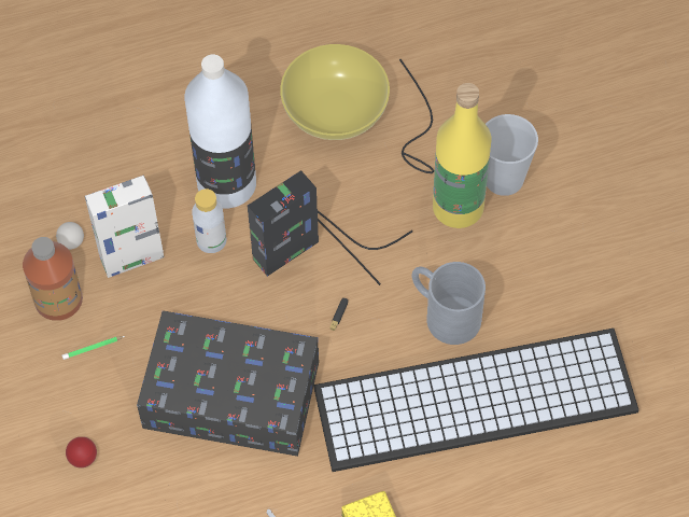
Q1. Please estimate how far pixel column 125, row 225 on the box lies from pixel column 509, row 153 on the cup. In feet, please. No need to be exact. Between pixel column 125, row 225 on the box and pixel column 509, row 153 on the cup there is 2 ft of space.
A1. 2 ft

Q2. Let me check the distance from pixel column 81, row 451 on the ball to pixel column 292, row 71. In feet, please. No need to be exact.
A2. 2 ft

